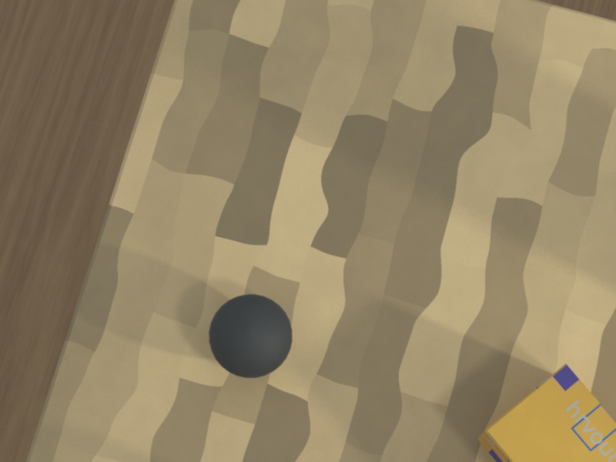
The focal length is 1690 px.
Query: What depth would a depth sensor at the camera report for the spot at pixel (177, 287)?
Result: 83 cm
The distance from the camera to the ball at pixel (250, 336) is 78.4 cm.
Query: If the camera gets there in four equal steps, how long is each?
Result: 19.6 cm
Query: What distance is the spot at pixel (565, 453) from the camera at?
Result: 77.3 cm
